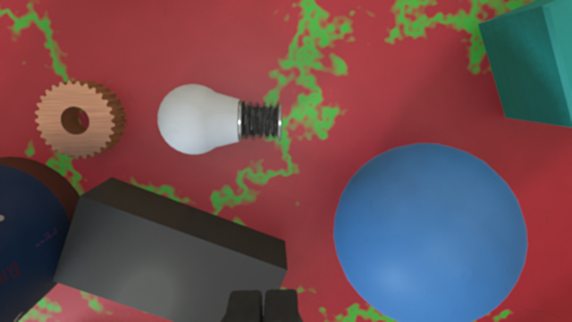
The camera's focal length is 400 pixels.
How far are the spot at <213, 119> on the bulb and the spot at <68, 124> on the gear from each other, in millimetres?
63 mm
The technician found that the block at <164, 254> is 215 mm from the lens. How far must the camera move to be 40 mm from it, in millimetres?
175 mm
